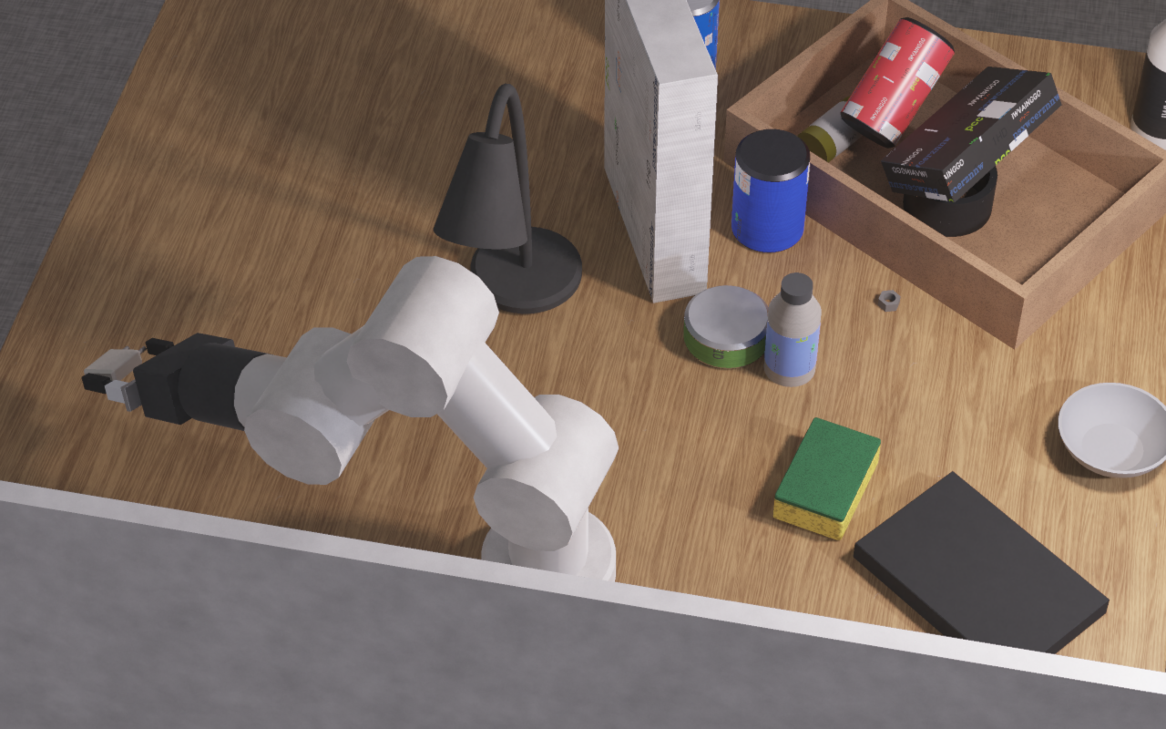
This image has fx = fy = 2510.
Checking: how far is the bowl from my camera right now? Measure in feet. 7.8 ft
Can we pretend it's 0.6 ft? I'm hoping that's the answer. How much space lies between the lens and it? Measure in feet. 7.8 ft
